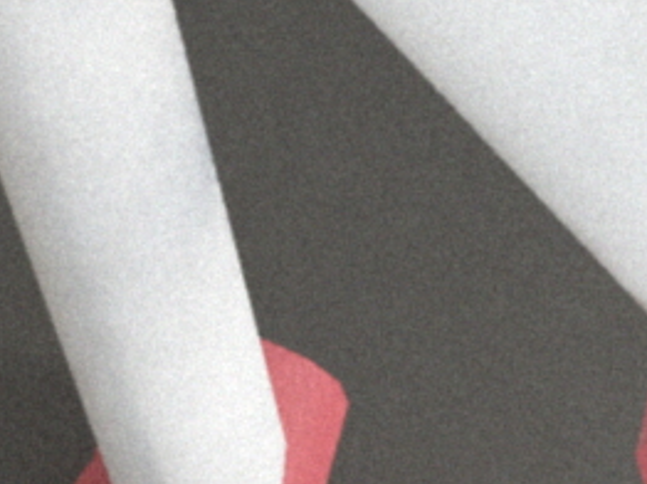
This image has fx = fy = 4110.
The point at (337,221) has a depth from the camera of 1360mm.
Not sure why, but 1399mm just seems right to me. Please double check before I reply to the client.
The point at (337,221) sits 1360mm from the camera.
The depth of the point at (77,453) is 1324mm.
